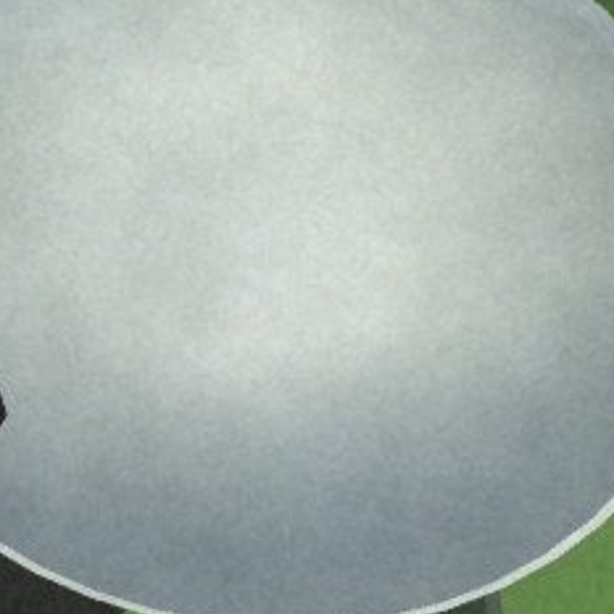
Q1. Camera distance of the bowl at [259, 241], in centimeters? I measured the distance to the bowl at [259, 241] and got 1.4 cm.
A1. That 1.4 cm doesn't fit this picture. I'd estimate 18.5 cm.

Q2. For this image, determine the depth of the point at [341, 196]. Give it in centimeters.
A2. Estimated at 17.6 cm.

